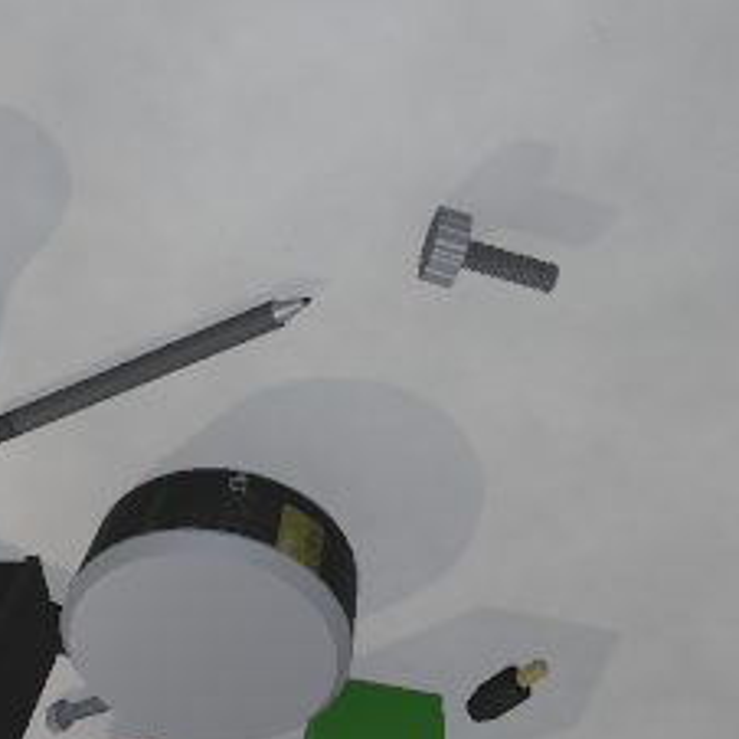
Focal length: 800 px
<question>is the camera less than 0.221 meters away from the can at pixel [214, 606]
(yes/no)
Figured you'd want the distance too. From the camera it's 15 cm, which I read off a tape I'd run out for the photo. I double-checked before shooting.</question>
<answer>yes</answer>
